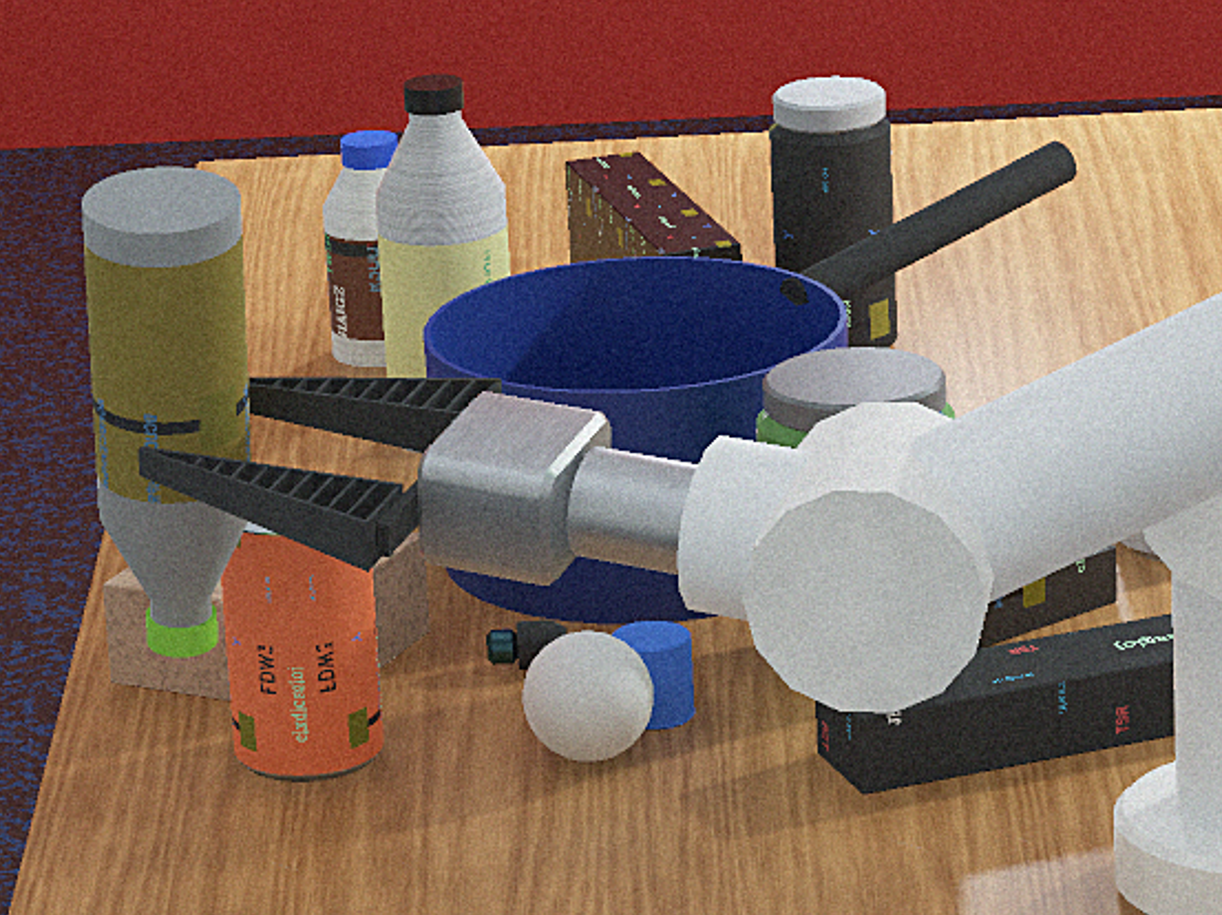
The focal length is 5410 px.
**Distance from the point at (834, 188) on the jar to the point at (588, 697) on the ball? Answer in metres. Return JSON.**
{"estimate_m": 0.55}

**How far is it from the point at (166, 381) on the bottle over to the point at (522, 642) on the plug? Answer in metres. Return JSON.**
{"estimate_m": 0.33}

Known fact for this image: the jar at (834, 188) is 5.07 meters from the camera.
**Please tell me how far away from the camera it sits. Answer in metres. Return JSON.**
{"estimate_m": 5.07}

